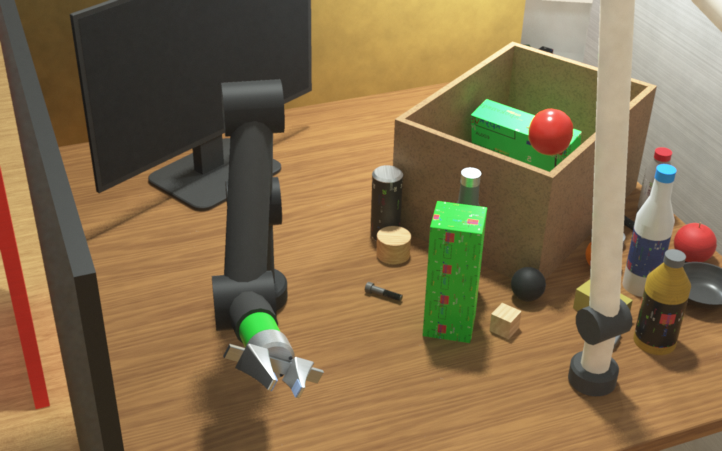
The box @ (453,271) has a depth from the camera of 1.533 meters.
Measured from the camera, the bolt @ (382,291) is 1.686 meters away.
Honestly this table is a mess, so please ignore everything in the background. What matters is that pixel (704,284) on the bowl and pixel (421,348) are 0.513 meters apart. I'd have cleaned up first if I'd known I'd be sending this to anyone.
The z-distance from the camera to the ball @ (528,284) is 1.657 meters.
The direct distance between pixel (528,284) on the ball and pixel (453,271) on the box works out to 0.183 meters.
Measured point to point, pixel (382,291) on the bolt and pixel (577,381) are 0.354 meters apart.
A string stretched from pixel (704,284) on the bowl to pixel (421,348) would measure 0.513 meters.
